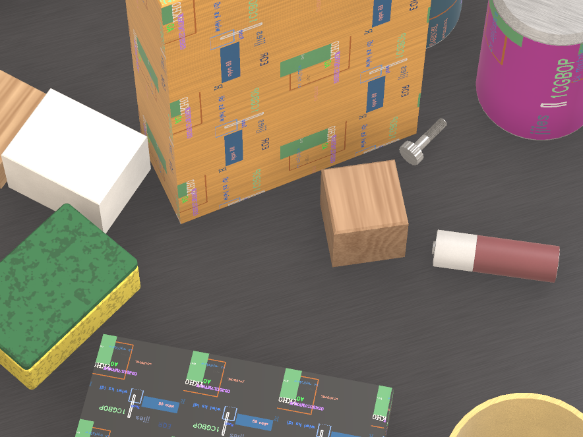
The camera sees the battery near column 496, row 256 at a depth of 115 centimetres.
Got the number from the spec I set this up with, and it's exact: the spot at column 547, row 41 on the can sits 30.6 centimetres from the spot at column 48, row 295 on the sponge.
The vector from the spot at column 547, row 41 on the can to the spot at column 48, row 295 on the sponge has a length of 30.6 centimetres.
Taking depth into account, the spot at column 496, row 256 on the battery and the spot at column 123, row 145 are 22 centimetres apart.
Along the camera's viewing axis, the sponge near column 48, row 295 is 112.2 centimetres out.
